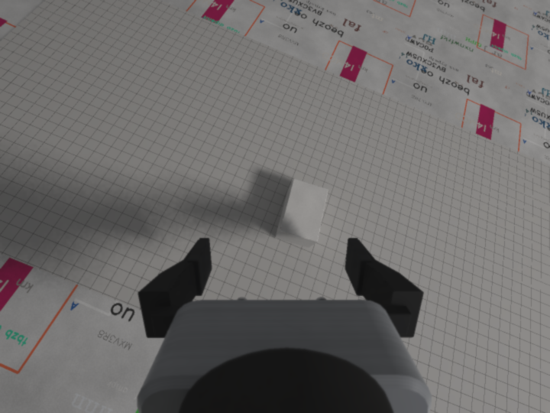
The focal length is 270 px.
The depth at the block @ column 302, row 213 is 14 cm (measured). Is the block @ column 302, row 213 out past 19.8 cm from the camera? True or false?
False.

